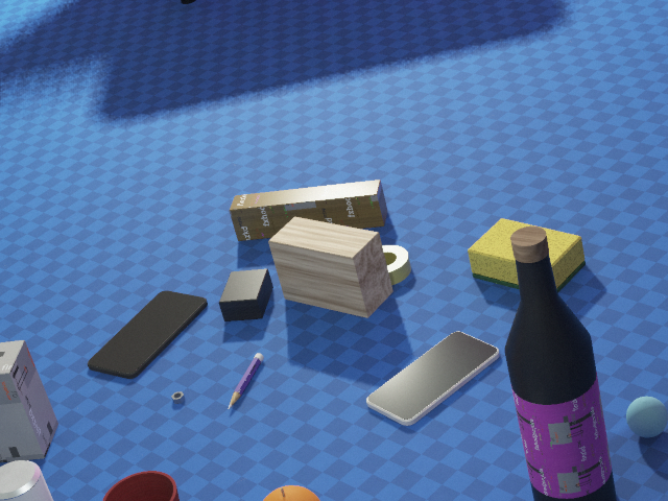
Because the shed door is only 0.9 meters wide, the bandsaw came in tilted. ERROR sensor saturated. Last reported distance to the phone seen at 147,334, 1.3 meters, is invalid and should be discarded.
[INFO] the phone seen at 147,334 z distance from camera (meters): 1.8
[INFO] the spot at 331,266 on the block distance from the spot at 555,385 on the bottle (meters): 0.5
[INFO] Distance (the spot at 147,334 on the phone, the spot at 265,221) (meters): 0.2
